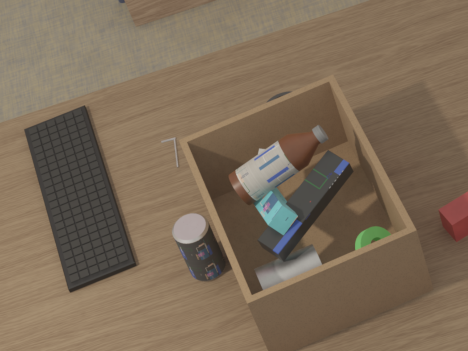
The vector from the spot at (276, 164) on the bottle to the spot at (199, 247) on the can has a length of 20 cm.
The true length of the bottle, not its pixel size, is 18 cm.
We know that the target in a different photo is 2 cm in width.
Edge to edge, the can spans 6 cm.
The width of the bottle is 6 cm.
